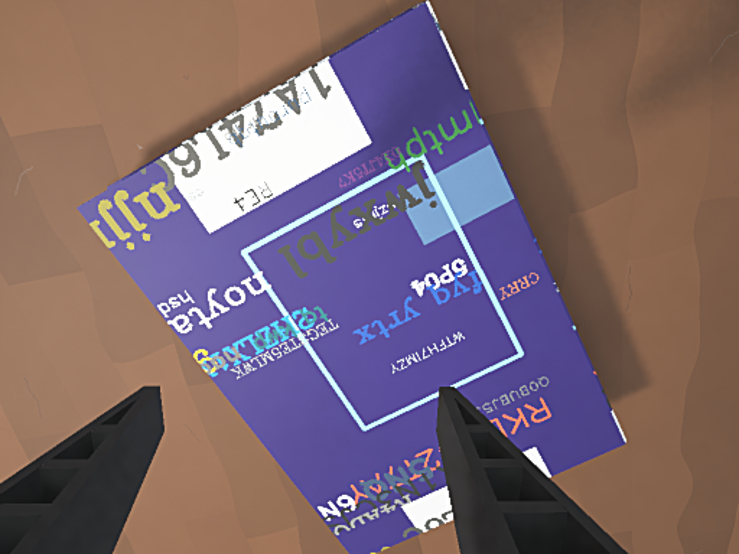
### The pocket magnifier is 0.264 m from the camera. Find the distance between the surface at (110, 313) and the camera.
0.232 m

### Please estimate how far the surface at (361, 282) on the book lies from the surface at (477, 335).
0.048 m

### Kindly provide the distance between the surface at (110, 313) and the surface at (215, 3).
0.125 m

